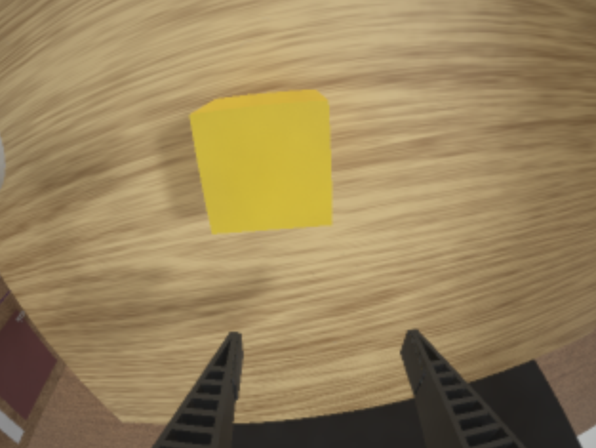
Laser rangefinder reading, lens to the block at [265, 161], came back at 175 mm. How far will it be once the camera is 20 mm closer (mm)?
155 mm.
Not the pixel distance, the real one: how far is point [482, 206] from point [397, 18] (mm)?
184 mm.
